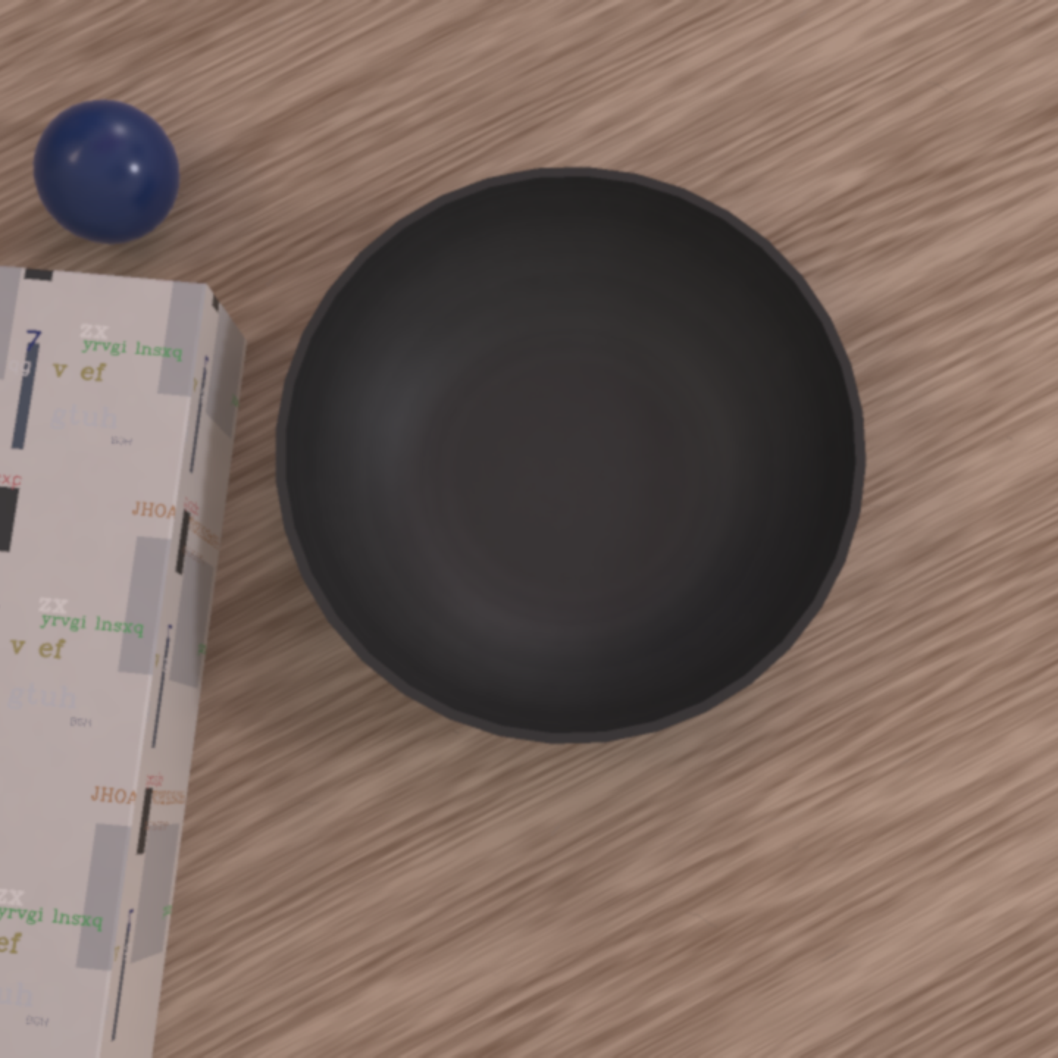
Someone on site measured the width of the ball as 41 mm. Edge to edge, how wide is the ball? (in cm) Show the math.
Actual size = 4.1 cm (given)
There's nothing to calculate: the width is 4.1 cm.
